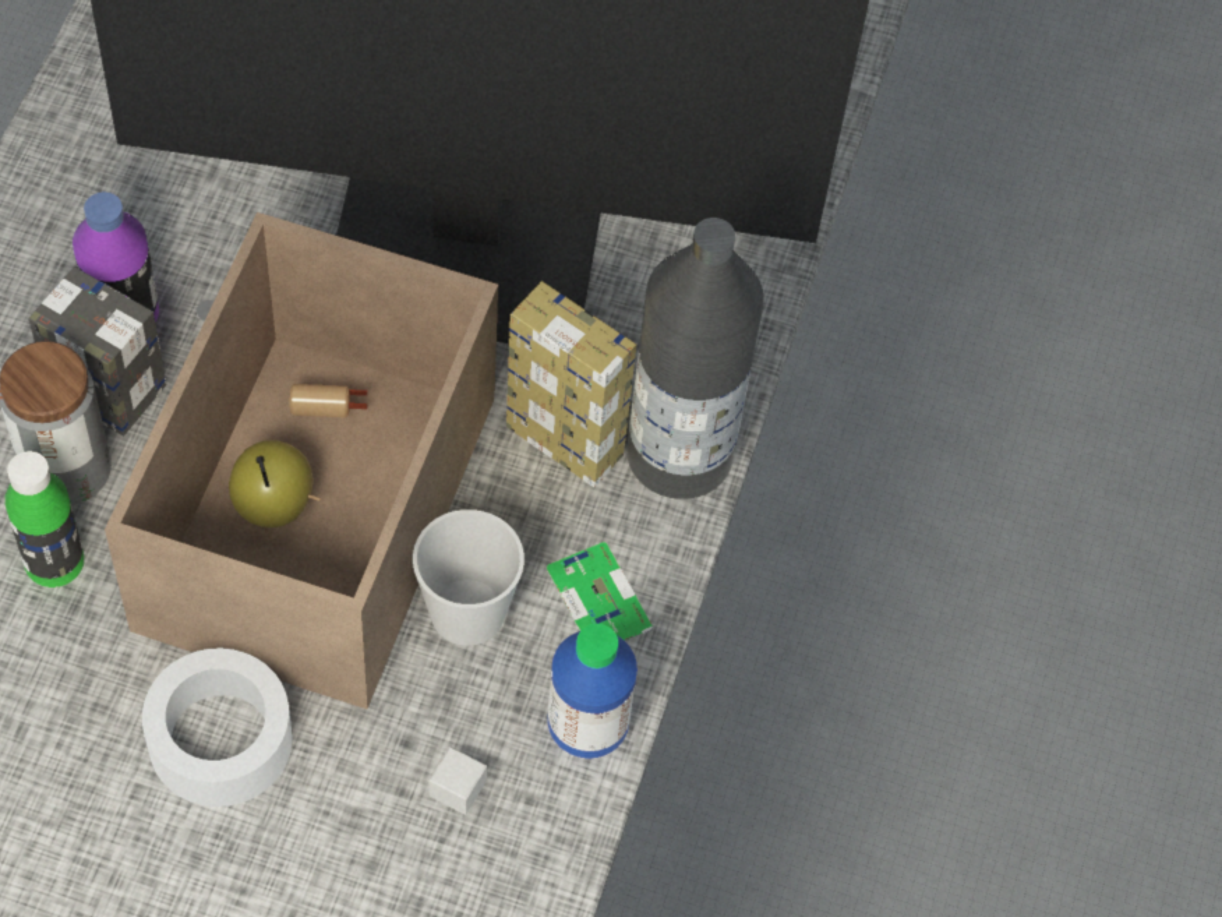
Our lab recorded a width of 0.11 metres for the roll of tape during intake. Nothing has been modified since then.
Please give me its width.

0.11 metres.

